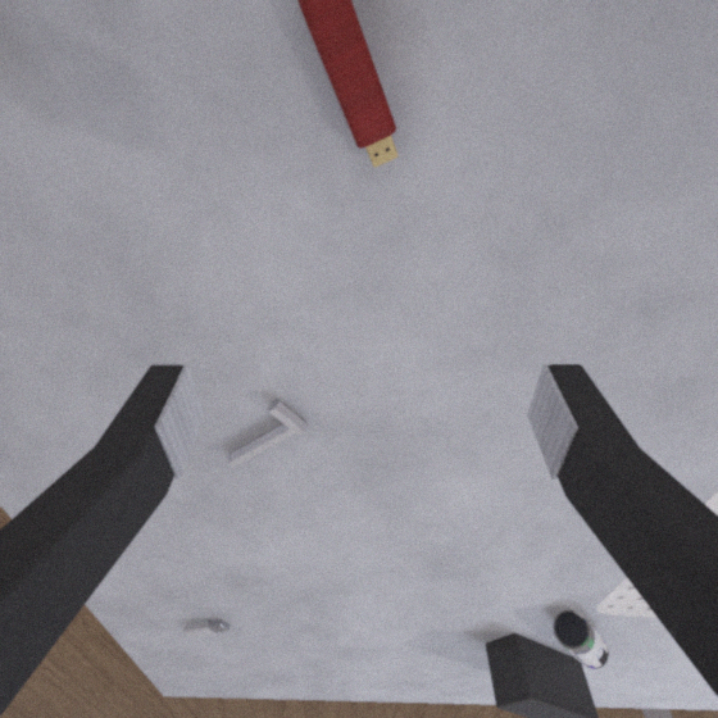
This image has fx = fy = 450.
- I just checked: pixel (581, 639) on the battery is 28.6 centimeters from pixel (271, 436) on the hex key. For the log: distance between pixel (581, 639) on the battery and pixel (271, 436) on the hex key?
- 28.6 centimeters
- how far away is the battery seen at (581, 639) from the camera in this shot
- about 32.7 centimeters
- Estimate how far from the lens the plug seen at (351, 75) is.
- about 12.1 centimeters
